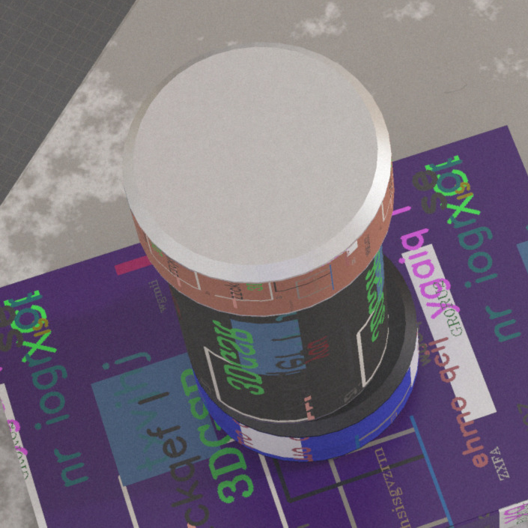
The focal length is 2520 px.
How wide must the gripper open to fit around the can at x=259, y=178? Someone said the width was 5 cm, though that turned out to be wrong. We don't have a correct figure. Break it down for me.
Depth ≈ 79.2 cm
Opposite edges: (126, 196), (391, 162)
Apparent size = √((391 - 126)² + (196 - 162)²) = 267 px
Actual size = depth · apparent size / focal length = 79.2 · 267 / 2520 = 8.4 cm
